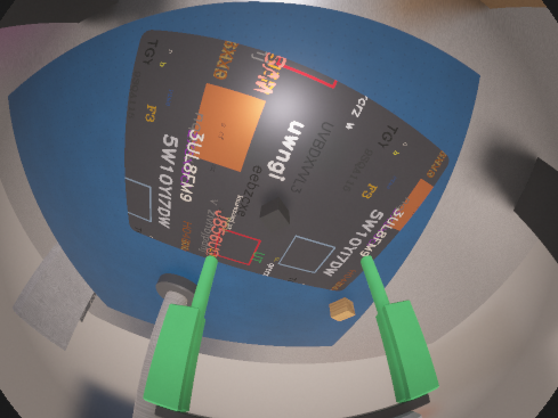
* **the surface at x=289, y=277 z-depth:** 30 cm
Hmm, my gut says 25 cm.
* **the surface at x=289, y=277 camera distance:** 30 cm
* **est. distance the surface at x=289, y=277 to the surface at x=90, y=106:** 36 cm
